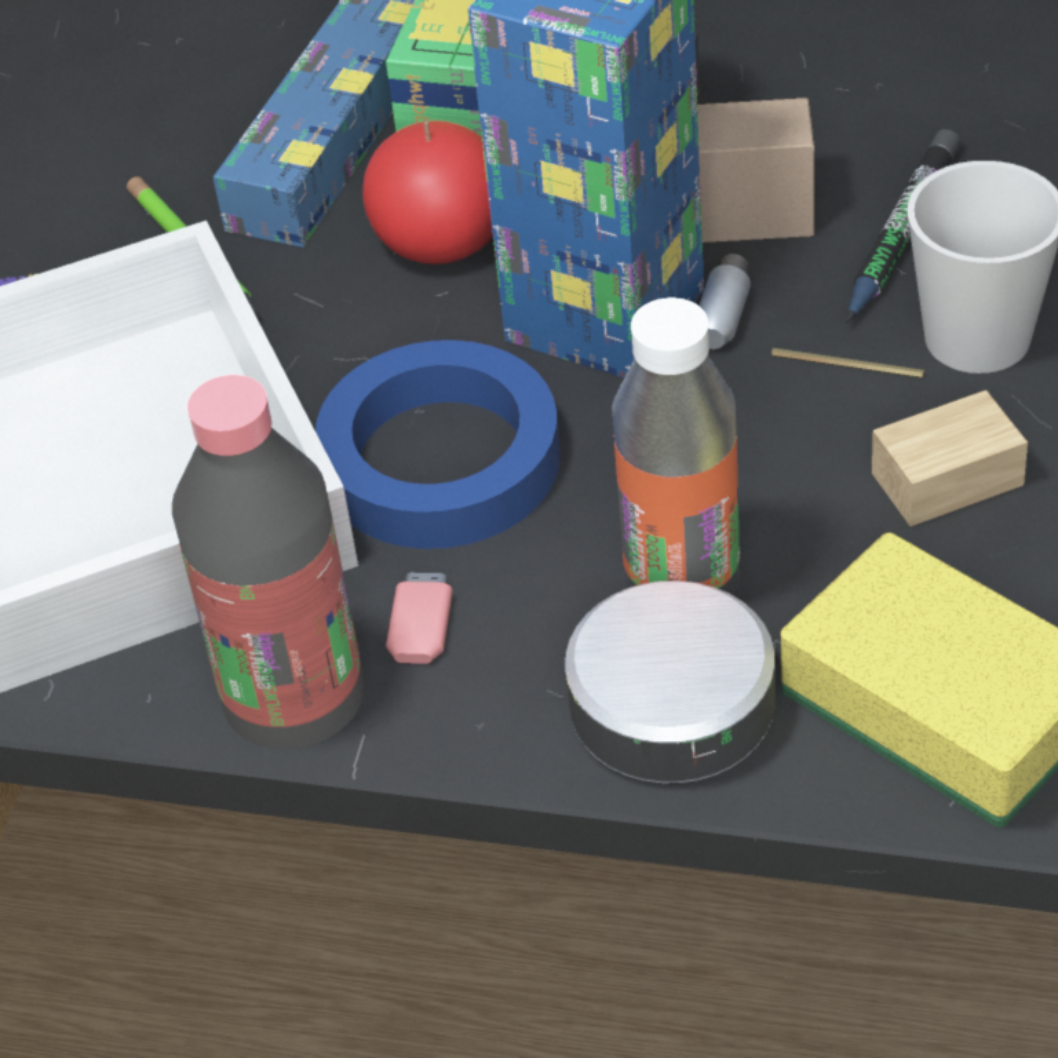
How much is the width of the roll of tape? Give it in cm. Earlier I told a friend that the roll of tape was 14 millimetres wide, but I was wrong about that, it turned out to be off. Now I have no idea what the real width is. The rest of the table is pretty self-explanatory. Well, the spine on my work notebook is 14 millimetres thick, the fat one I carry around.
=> The width of the roll of tape is 10.4 cm.
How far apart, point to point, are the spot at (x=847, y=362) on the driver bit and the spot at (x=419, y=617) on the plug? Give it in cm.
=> A string stretched from the spot at (x=847, y=362) on the driver bit to the spot at (x=419, y=617) on the plug would measure 24.6 cm.
